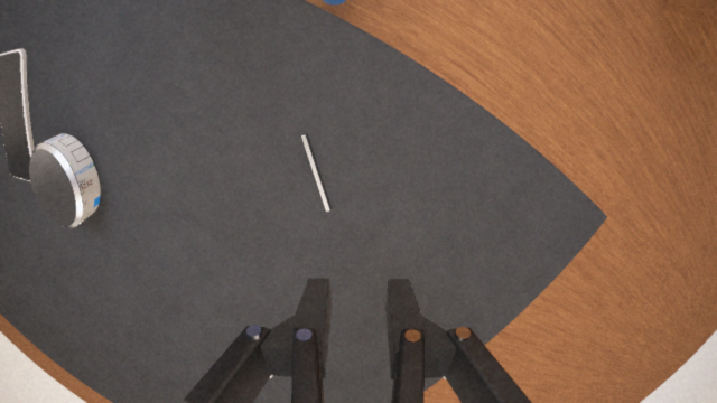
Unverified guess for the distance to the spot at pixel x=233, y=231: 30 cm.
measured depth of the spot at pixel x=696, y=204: 98 cm
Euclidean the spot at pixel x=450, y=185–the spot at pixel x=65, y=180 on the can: 31 cm
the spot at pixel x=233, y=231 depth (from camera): 24 cm
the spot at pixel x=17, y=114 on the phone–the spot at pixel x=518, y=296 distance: 54 cm
